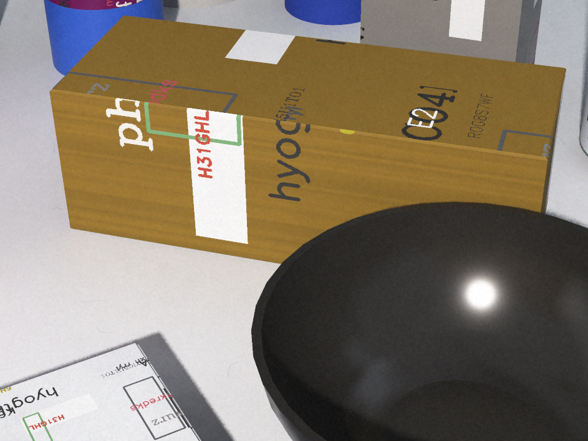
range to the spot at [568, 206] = 47.6 cm.
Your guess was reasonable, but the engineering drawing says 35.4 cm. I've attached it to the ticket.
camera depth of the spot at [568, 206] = 35.4 cm.
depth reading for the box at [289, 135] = 30.4 cm.
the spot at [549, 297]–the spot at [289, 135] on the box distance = 8.1 cm.
